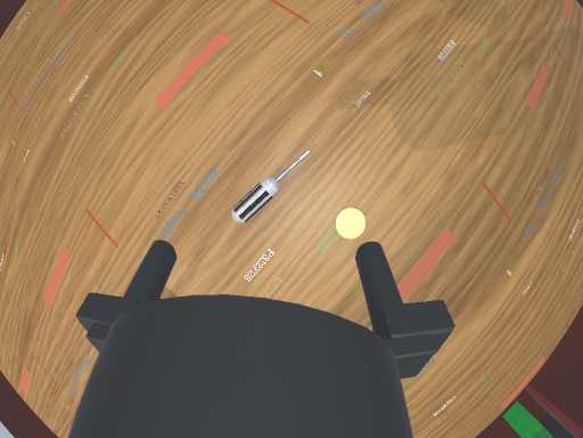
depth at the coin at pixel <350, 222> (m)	0.223
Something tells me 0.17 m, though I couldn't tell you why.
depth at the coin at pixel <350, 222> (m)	0.223
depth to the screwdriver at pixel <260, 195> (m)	0.209
